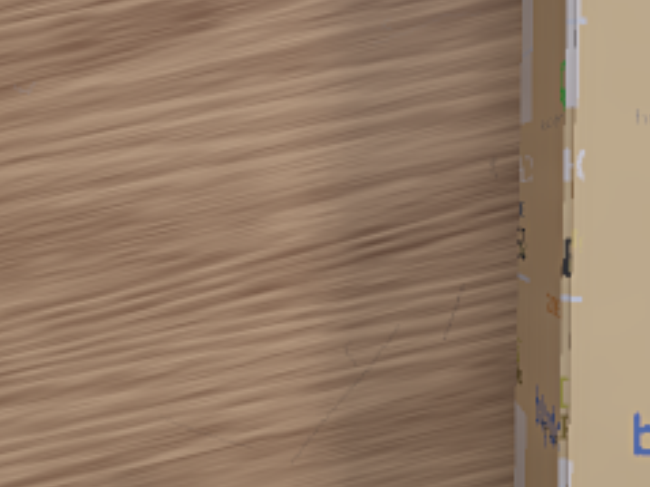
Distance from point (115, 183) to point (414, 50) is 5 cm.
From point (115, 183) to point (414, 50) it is 5 cm.
